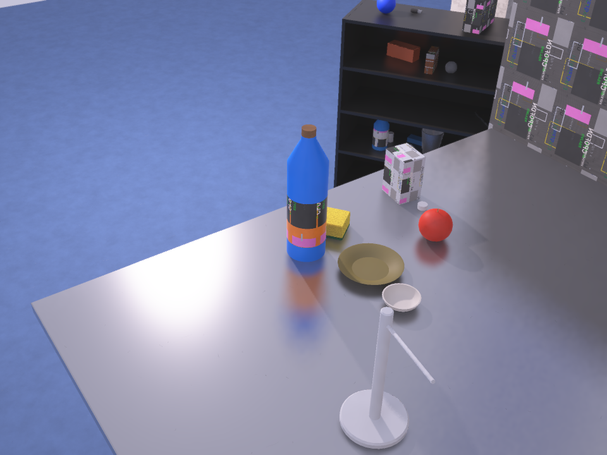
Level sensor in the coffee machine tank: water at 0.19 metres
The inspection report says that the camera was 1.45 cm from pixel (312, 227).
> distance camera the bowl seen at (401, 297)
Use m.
1.41 metres
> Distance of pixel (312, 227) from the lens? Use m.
About 1.45 metres, going by the photo. Is 1.45 cm a typo?
